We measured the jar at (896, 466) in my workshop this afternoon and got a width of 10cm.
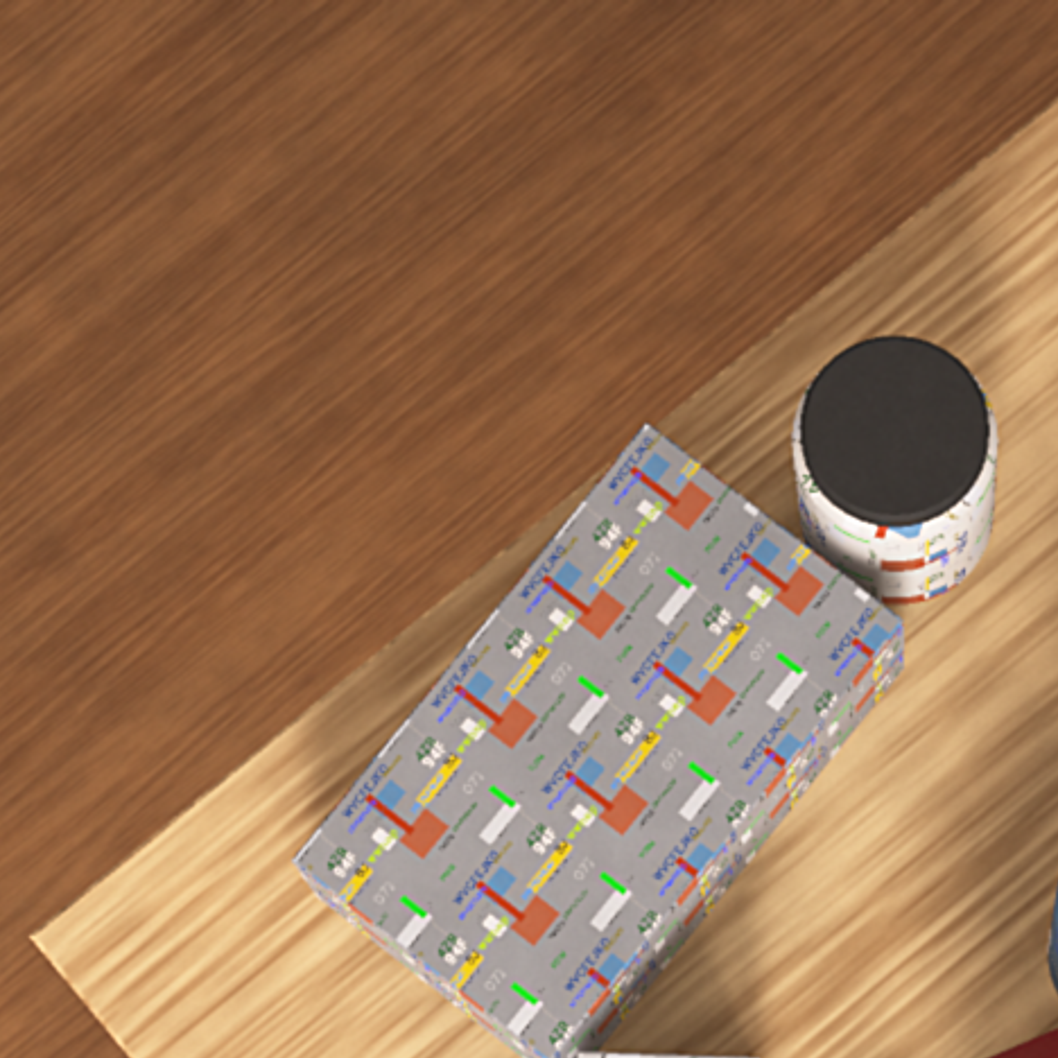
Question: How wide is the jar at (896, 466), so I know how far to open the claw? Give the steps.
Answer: True size = 10.0 cm (as stated)
No estimate is needed, so the answer is 10.0 cm.
